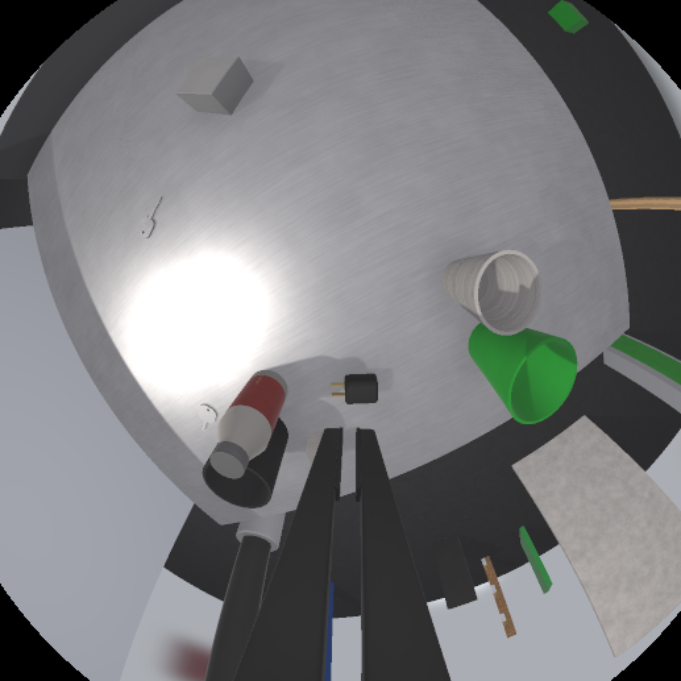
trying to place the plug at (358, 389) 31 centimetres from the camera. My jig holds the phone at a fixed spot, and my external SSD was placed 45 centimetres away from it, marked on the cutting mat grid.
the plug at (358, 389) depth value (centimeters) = 26.8
